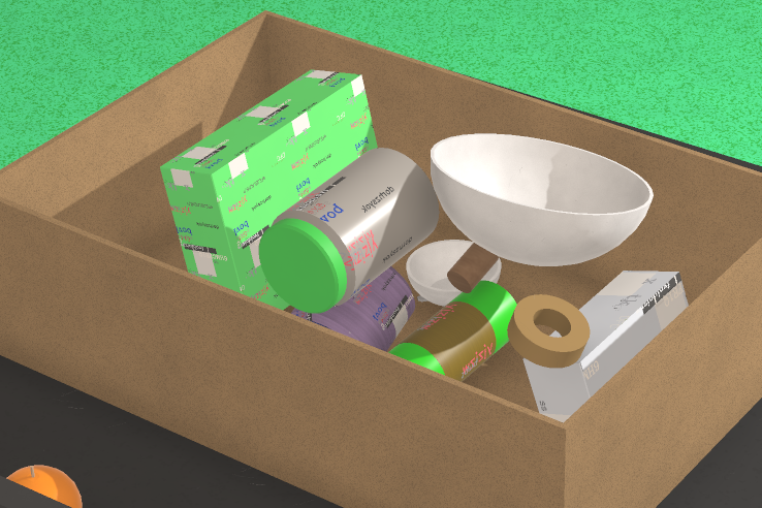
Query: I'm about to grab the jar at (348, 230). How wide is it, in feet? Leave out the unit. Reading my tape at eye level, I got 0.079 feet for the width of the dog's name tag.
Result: 0.3
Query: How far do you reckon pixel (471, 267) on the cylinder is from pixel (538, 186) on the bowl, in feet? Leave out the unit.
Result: 0.3
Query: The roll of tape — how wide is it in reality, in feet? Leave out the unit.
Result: 0.2
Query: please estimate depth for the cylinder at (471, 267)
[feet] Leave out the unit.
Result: 6.5
